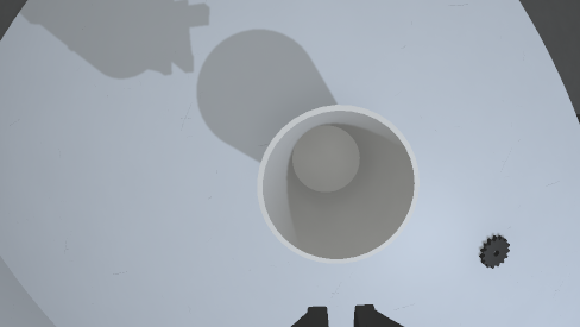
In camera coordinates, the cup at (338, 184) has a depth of 27 centimeters.
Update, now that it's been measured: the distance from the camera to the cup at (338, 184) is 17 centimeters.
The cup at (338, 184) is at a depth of 17 centimeters.
